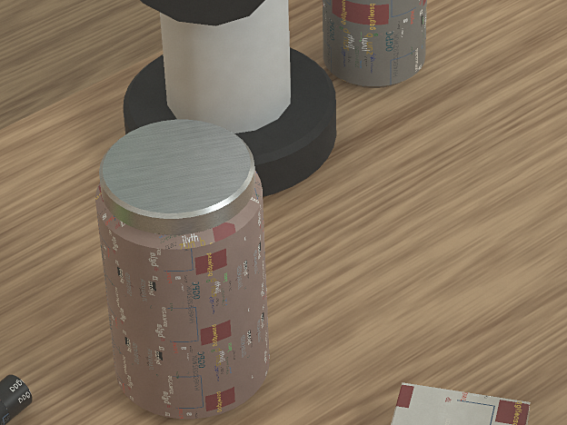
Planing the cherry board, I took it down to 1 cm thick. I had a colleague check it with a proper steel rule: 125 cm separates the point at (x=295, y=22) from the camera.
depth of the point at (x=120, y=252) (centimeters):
92
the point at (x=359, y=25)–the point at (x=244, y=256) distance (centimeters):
27
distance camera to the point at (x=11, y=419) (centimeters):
98
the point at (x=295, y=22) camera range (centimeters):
125
